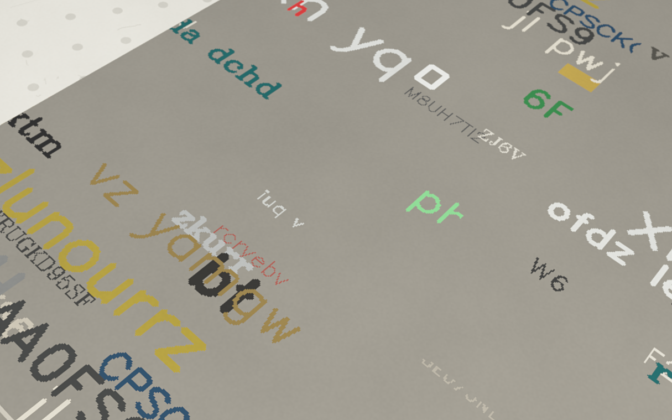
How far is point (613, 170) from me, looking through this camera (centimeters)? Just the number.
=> 20.8
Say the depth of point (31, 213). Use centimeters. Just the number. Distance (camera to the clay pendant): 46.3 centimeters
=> 18.1
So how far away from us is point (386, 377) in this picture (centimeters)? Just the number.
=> 16.6
